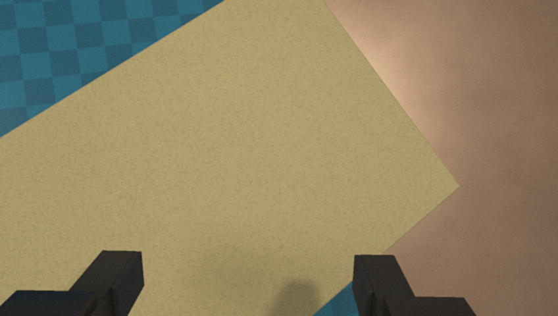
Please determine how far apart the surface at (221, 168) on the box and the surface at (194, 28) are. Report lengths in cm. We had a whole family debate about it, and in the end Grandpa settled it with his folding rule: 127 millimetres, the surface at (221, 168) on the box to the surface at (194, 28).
12.7 cm
